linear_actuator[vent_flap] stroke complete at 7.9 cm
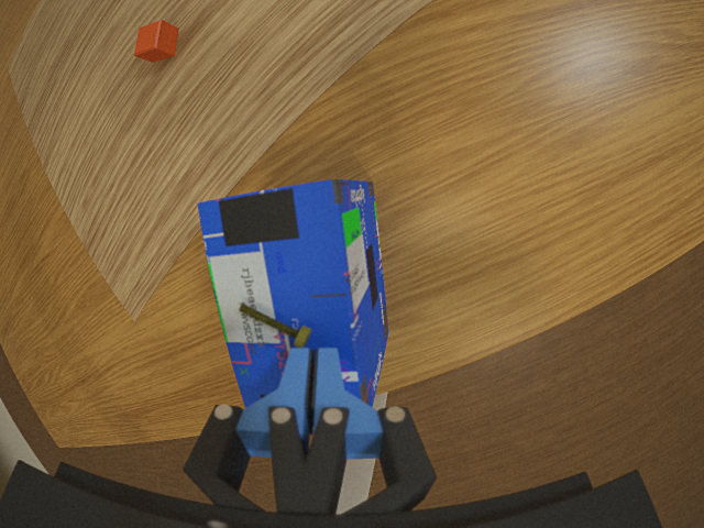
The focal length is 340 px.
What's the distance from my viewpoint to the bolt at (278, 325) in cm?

10.2 cm

